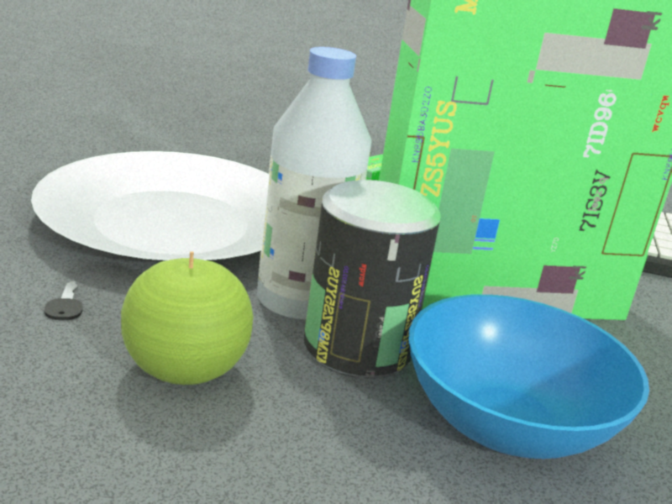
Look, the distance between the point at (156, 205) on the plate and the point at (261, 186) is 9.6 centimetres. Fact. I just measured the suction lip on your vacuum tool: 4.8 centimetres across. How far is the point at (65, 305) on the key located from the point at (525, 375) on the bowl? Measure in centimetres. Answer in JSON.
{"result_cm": 30.8}
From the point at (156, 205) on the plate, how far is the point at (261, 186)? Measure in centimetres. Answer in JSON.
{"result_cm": 9.6}
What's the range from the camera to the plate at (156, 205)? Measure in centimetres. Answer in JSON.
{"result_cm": 71}
